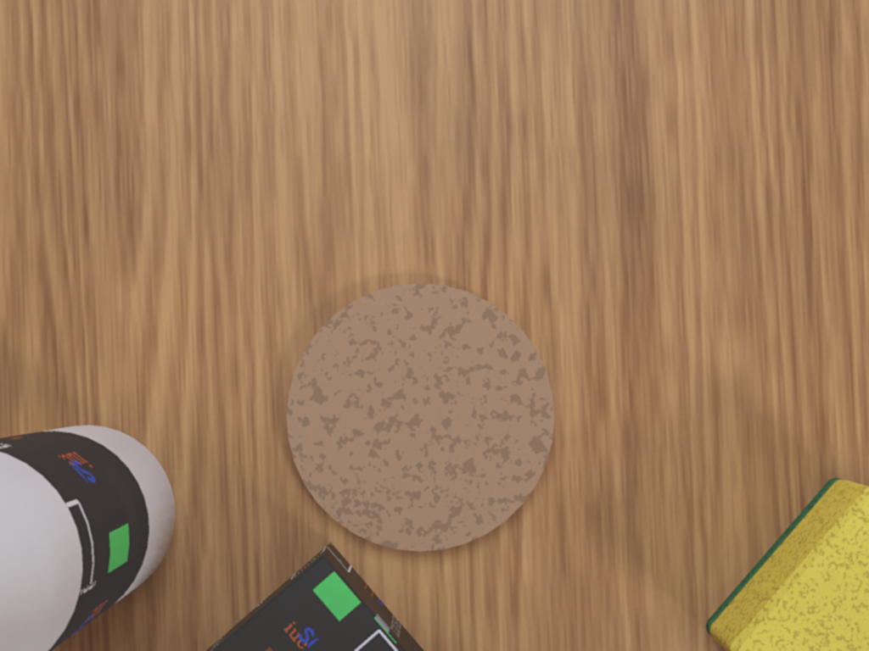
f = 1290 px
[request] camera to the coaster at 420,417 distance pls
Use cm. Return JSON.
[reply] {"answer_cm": 43.3}
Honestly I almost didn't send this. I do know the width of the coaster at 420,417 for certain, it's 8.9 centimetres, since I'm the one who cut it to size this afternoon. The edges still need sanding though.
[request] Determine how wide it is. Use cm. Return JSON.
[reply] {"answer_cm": 8.9}
